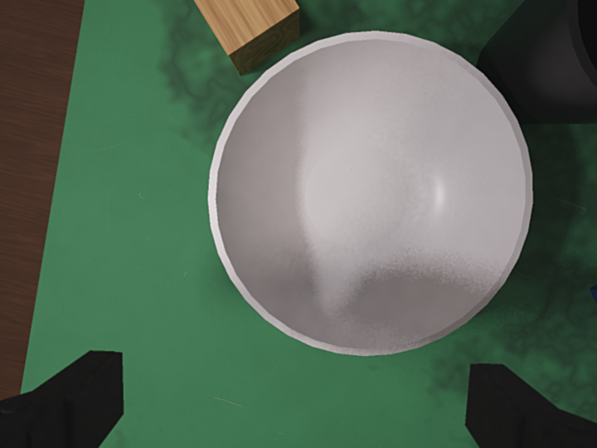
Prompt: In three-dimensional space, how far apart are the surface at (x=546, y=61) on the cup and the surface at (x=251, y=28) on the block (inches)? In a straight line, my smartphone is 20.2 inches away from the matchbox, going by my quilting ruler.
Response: It comes to 4.4 inches.

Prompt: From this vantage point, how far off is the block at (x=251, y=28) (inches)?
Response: Estimated at 6.5 inches.

